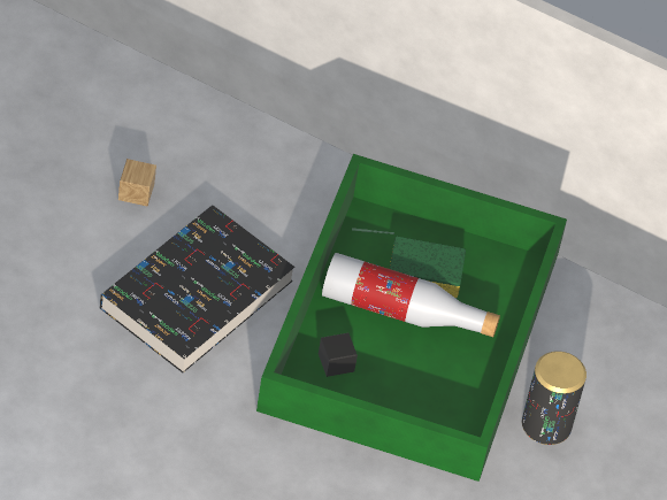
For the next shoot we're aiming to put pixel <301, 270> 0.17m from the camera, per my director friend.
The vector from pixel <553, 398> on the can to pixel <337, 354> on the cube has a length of 0.29m.
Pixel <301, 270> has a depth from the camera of 4.48m.
